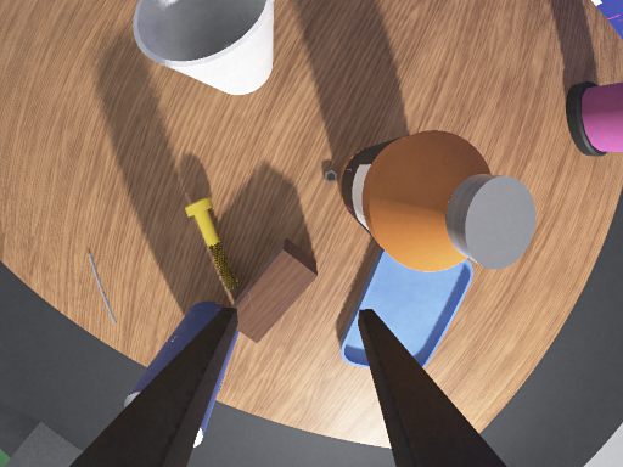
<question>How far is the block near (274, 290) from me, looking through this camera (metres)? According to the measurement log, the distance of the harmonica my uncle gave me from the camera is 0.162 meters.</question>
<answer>~0.217 meters.</answer>
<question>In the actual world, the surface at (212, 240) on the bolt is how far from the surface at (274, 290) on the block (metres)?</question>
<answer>~0.065 meters.</answer>
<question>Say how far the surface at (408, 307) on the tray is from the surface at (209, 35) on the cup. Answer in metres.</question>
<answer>~0.289 meters.</answer>
